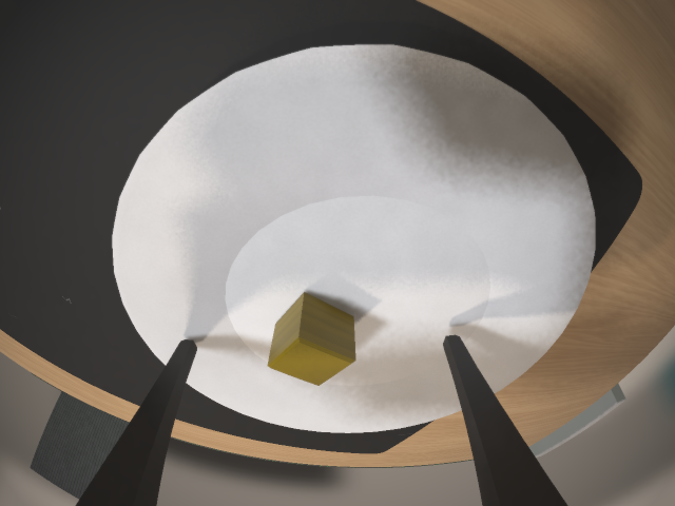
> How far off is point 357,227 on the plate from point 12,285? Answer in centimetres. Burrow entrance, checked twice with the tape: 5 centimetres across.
approx. 25 centimetres
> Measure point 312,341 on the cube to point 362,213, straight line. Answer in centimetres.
approx. 4 centimetres
